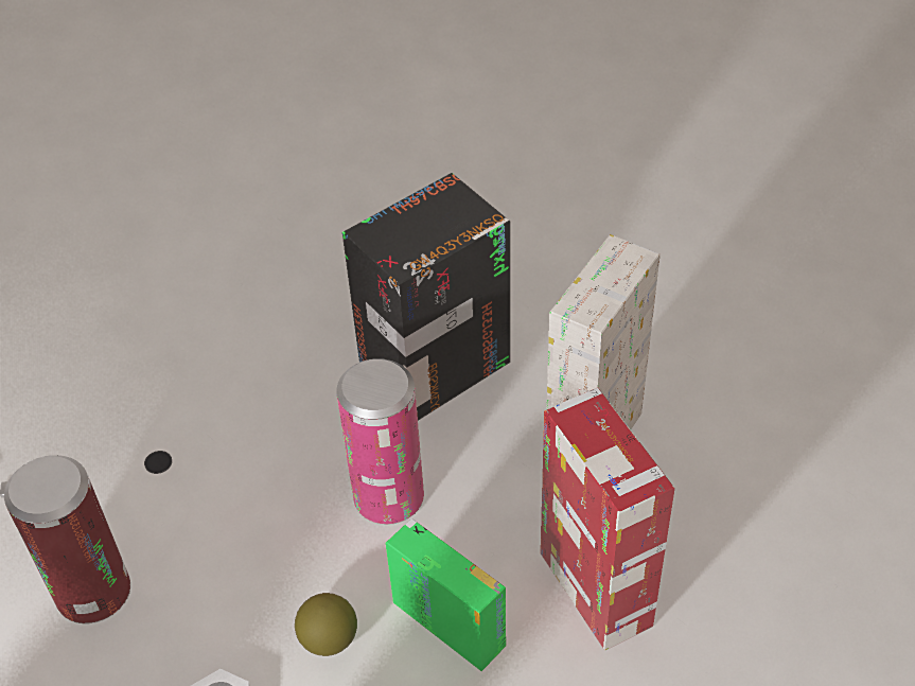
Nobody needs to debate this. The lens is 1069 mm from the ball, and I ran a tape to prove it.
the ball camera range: 1069 mm
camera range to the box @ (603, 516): 985 mm
